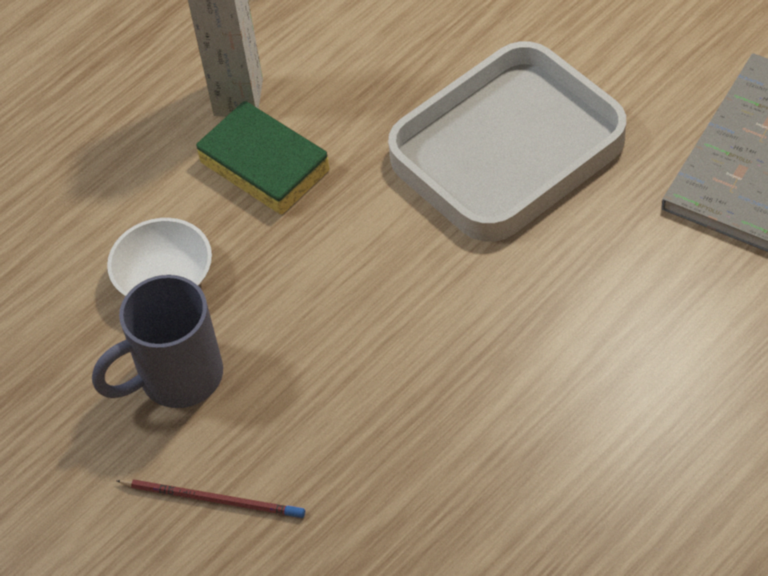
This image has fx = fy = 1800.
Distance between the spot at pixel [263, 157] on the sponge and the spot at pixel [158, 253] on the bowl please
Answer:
0.12 metres
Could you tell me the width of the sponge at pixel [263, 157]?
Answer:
0.07 metres
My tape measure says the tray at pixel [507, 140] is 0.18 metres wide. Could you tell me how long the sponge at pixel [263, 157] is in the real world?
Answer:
0.1 metres
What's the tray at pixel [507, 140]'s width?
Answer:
0.18 metres
